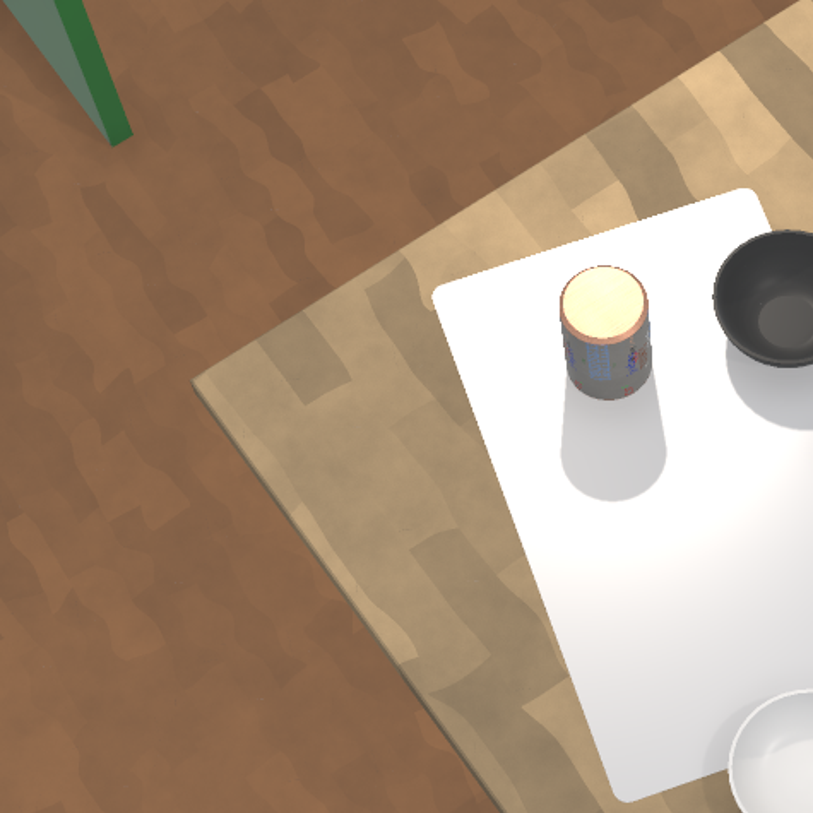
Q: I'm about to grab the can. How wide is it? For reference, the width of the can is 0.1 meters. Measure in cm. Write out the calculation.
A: Actual size ≈ 10.0 cm (as stated)
Answer: 10.0 cm
